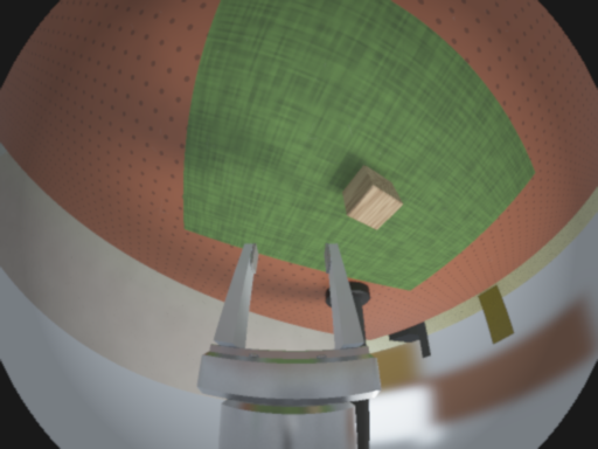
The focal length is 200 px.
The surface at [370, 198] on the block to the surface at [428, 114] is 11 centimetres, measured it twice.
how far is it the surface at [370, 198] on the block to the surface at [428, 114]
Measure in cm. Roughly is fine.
11 centimetres

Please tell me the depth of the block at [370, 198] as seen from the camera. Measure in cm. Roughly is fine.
about 18 centimetres

